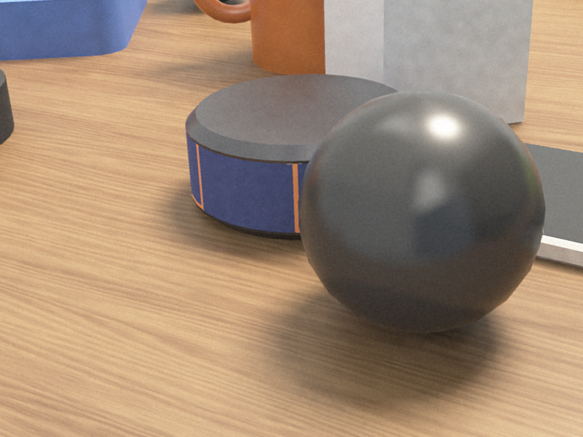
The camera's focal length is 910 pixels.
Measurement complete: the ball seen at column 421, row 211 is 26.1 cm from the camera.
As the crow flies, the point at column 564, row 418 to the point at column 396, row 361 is 5.5 cm.
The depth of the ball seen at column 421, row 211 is 26.1 cm.
